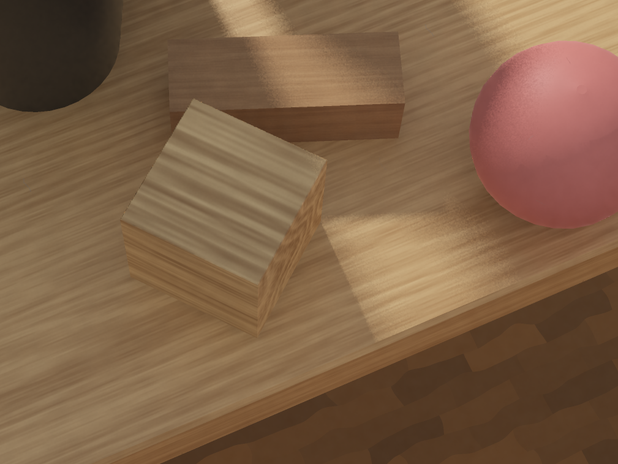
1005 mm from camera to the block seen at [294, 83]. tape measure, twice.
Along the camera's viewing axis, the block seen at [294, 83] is 1005 mm out.
